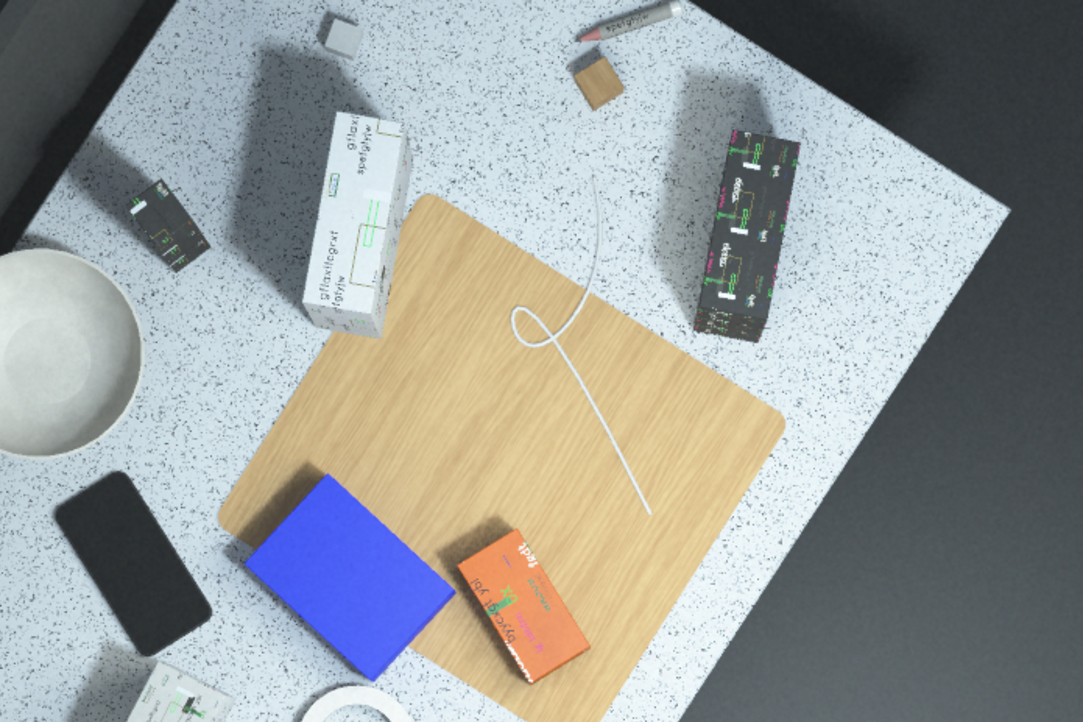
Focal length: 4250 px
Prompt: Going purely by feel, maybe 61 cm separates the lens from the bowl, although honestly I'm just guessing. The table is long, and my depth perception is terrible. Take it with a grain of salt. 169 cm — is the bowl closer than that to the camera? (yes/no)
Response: no

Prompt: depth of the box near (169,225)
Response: 369 cm

